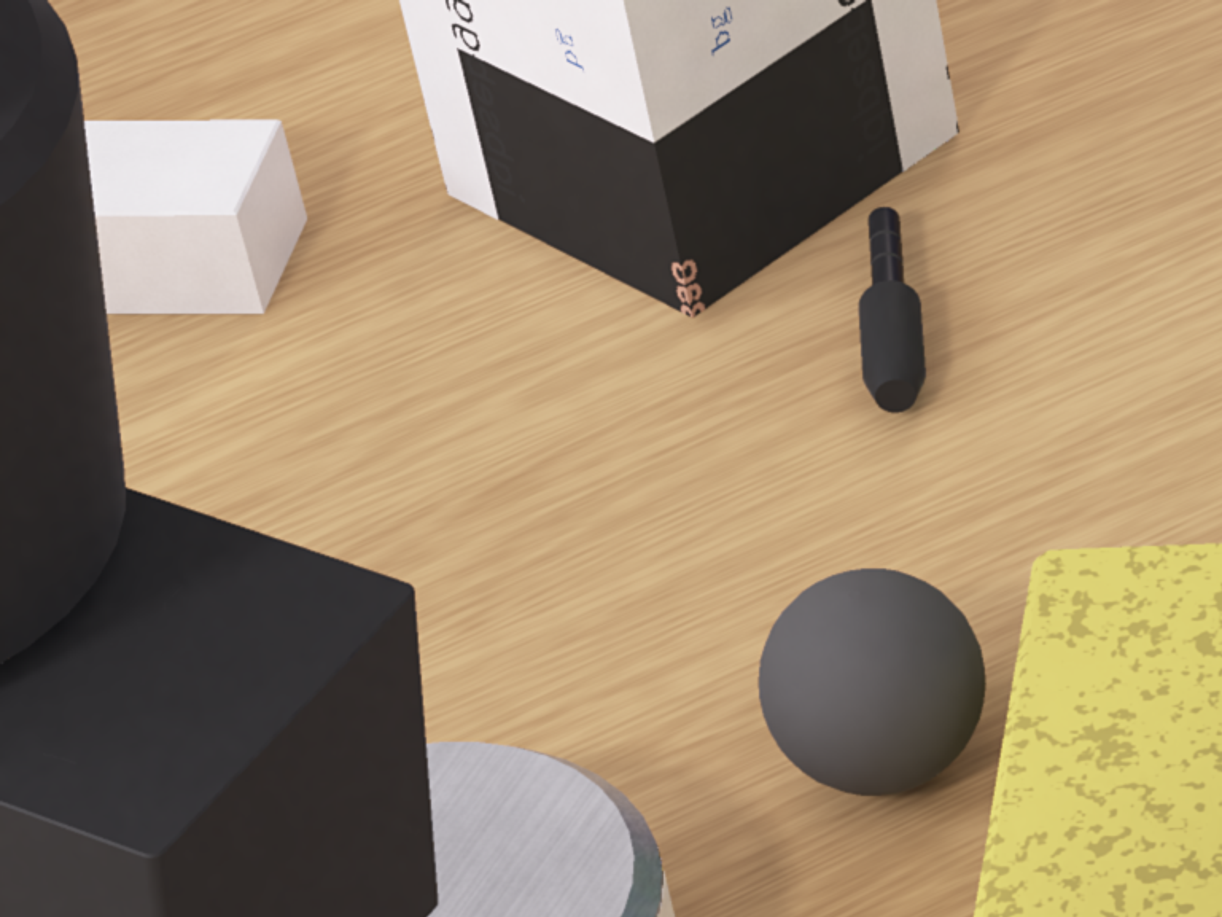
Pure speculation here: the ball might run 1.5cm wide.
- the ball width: 3.9cm
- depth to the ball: 98cm
